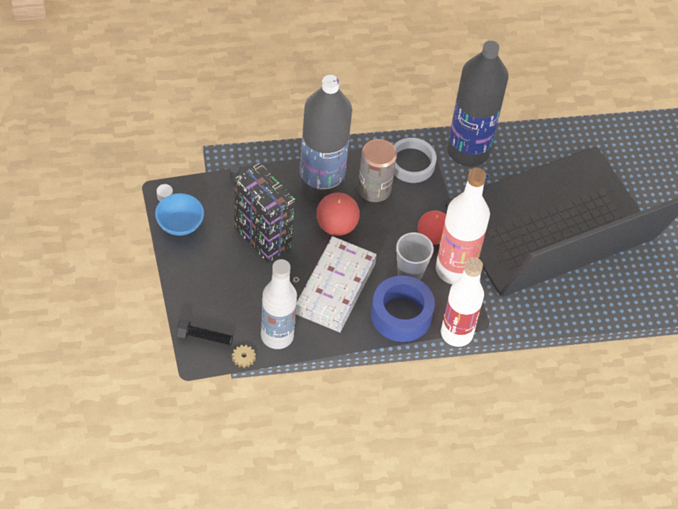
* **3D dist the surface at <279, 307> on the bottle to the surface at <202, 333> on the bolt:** 0.2 m
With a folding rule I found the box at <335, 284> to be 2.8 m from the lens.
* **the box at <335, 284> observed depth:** 2.8 m
